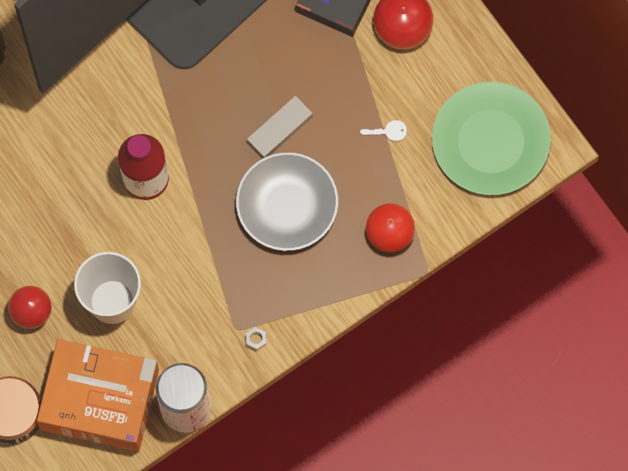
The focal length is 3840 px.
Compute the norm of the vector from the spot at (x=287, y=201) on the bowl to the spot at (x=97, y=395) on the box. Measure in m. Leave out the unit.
0.37

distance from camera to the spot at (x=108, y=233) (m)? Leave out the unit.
5.09

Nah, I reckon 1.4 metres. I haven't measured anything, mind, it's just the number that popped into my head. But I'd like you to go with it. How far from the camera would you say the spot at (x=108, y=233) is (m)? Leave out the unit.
5.09

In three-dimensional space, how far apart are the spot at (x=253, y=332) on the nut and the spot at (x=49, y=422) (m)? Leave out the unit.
0.3

